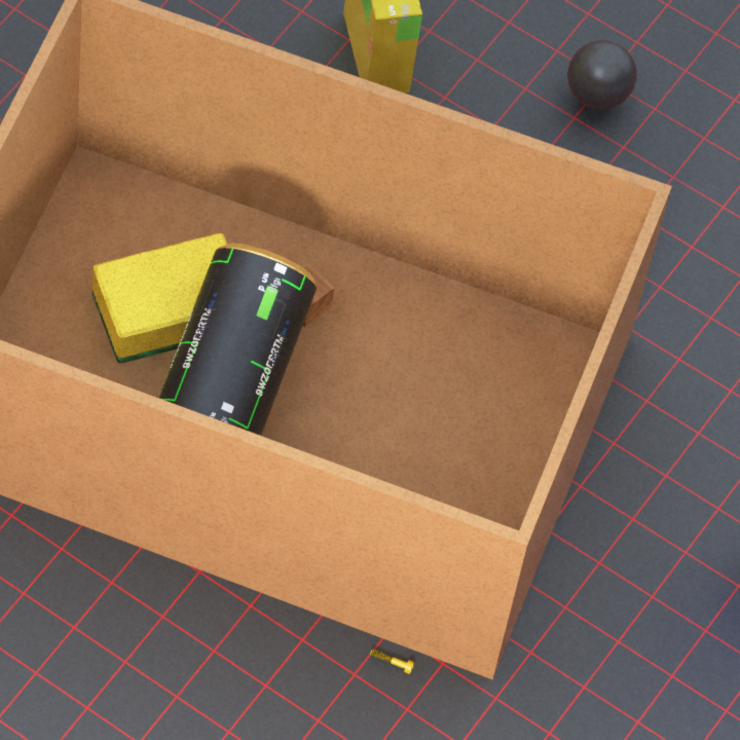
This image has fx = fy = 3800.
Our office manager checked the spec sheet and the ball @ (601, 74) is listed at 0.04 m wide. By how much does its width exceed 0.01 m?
0.03 m
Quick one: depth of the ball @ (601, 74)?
about 2.22 m
